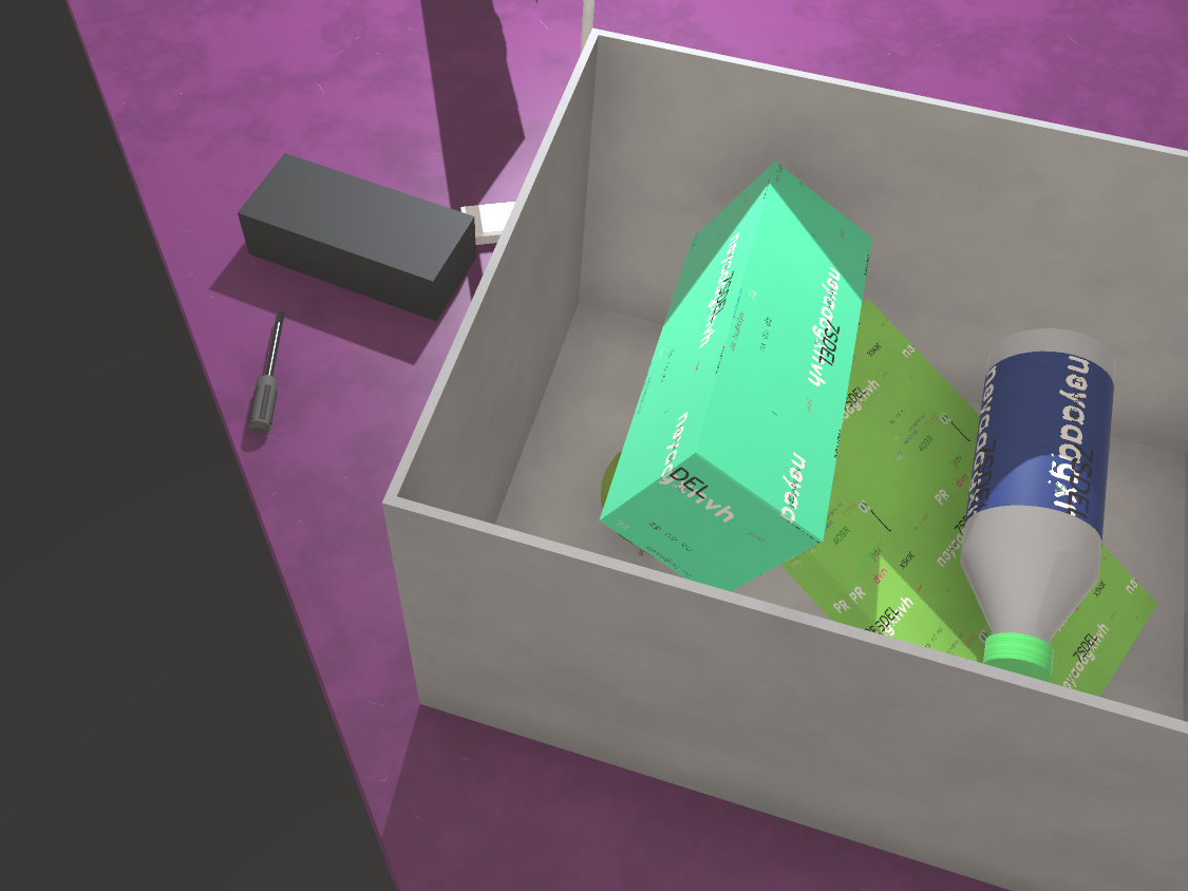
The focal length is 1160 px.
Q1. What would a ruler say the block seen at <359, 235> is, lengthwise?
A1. about 6.1 in

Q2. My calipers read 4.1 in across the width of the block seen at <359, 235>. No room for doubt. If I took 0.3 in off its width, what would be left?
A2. 3.8 in

